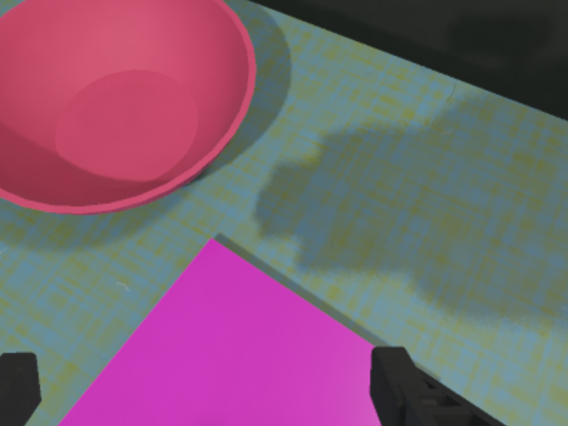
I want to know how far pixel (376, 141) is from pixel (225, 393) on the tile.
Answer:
about 5.4 in
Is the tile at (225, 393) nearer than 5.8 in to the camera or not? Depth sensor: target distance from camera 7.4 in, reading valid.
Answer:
no
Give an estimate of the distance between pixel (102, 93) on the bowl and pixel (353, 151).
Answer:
about 5.1 in
